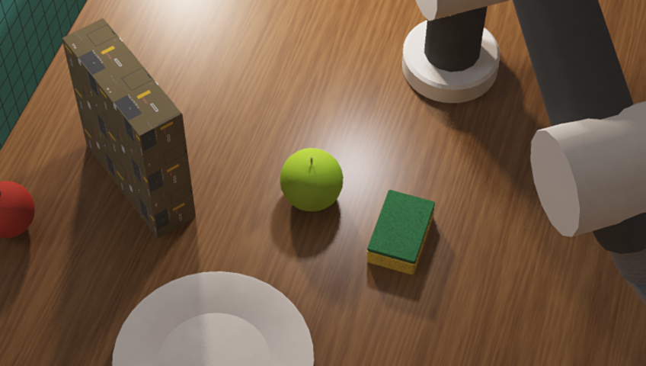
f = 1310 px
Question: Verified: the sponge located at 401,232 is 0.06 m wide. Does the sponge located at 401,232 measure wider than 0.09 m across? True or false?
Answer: false

